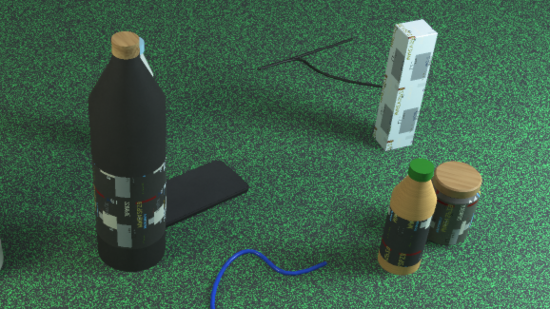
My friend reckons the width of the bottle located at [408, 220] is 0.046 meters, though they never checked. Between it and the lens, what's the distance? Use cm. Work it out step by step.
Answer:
Real size ≈ 5.4 cm
Edge pixels: (388, 211), (431, 221)
Size in pixels = √((431 - 388)² + (221 - 211)²) = 44 px
Focal length ≈ 960 px
Distance from the camera = focal length · real size / size in pixels = 960 · 5.4 / 44 = 117.8 cm
